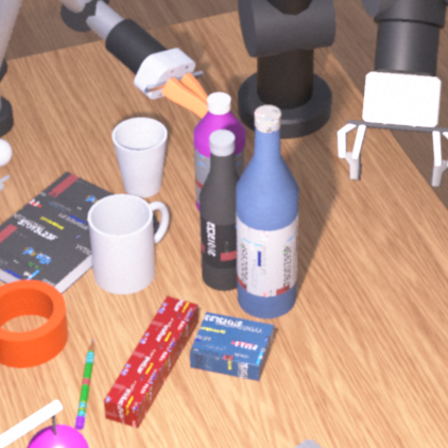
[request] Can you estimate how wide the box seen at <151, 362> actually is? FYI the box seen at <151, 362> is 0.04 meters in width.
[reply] 0.04 meters
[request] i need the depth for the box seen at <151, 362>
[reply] roughly 1.44 meters
